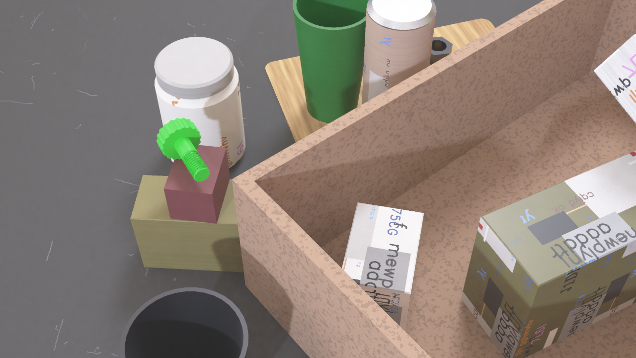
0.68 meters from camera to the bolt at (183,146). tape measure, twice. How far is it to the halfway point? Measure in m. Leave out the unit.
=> 0.34
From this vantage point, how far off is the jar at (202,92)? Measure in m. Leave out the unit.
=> 0.758
